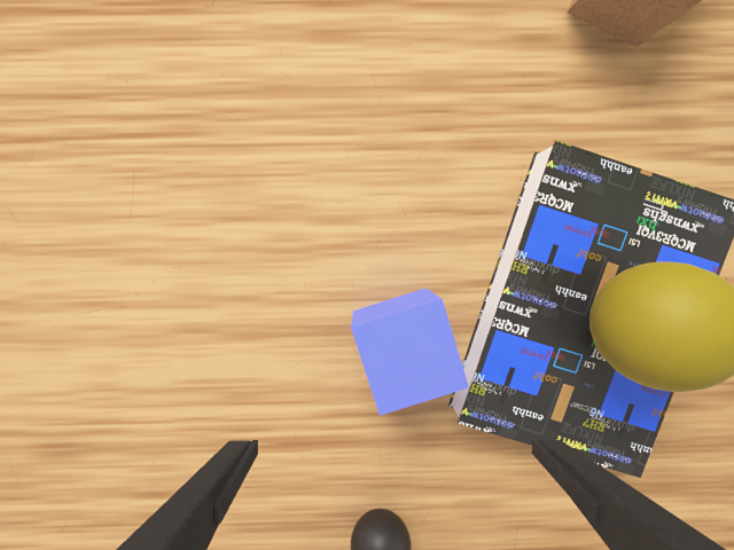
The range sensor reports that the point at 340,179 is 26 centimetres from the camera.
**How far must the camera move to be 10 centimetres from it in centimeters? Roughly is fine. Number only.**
16

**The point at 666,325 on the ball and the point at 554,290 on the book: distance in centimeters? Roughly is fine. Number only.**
7

